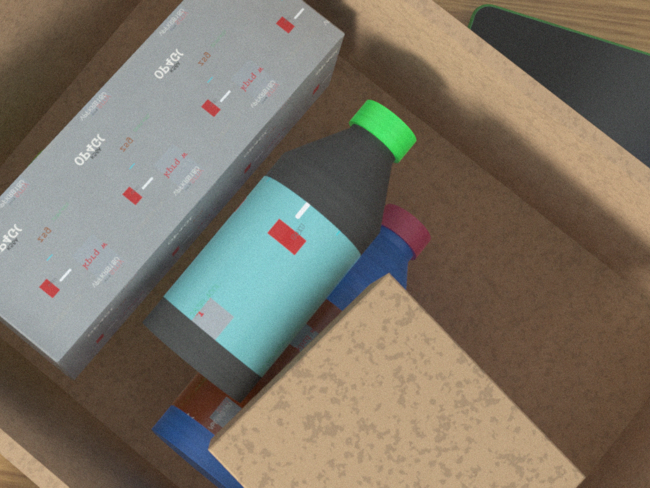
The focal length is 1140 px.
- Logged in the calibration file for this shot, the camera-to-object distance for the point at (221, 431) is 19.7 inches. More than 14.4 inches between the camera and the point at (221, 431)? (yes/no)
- yes
